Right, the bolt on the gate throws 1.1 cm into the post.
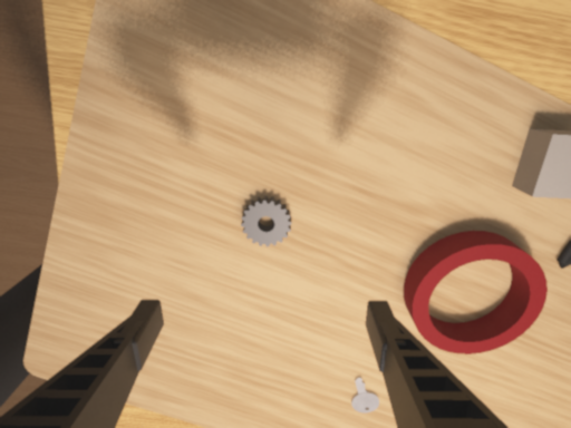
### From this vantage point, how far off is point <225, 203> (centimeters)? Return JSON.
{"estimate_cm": 26.5}

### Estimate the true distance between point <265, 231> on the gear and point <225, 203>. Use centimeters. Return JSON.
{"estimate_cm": 3.7}

